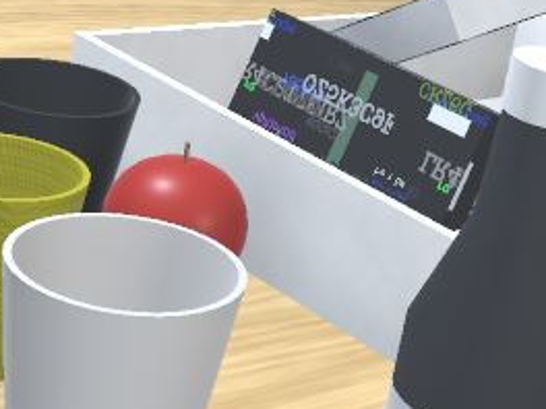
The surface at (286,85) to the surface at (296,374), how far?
About 20.5 cm, straight-line.
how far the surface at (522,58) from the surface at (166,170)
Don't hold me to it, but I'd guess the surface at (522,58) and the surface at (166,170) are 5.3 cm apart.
They're about 35.1 cm apart.
